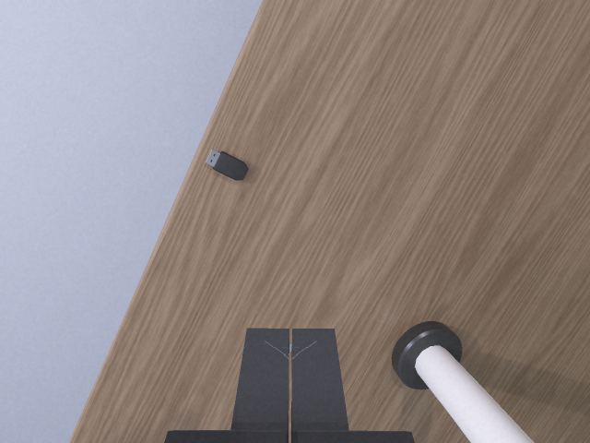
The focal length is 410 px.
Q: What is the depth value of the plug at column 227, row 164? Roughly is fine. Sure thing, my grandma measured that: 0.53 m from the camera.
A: 0.53 m
